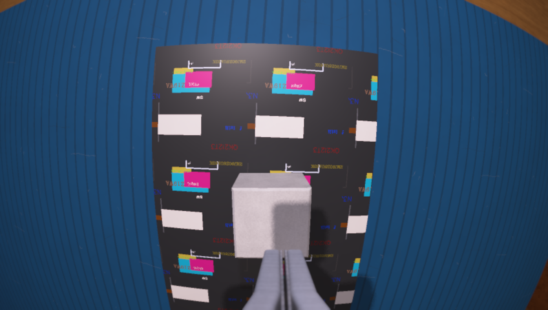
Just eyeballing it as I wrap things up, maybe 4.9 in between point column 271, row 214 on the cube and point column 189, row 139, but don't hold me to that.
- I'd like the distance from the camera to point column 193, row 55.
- 6.9 in.
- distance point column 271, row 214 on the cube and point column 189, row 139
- 3.3 in.
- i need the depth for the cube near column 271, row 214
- 5.8 in.
